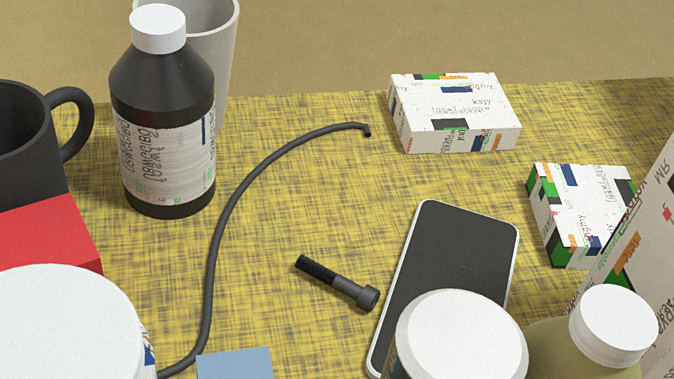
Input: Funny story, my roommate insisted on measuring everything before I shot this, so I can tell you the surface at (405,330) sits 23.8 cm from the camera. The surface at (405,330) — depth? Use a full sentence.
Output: The depth of the surface at (405,330) is 23.8 cm.
